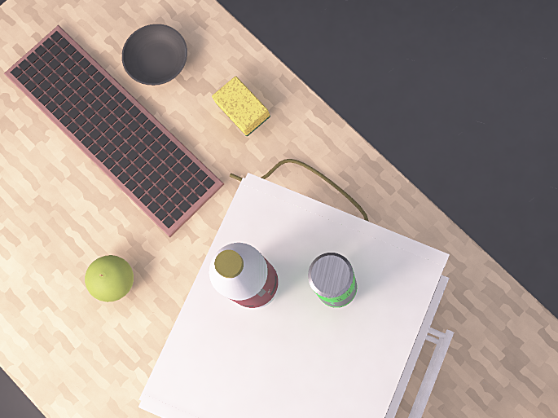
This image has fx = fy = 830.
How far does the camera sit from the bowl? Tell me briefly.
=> Close to 59.6 inches.
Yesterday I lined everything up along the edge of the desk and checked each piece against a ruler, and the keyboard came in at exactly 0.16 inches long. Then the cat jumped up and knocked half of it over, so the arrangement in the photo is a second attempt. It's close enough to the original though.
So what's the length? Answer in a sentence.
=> About 17 inches, going by the photo. Is 0.16 inches a typo?
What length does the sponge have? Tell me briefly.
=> Roughly 3.7 inches.
